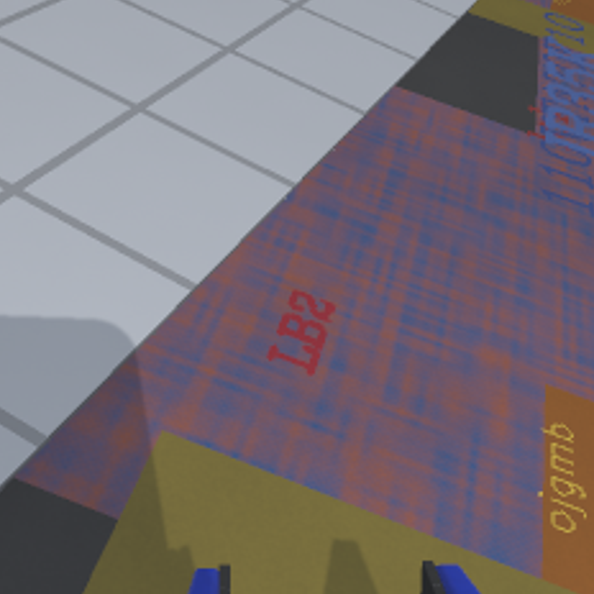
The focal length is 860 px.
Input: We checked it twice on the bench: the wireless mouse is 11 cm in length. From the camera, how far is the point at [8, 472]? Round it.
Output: Around 12 cm.
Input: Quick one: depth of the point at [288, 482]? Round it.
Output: Around 13 cm.
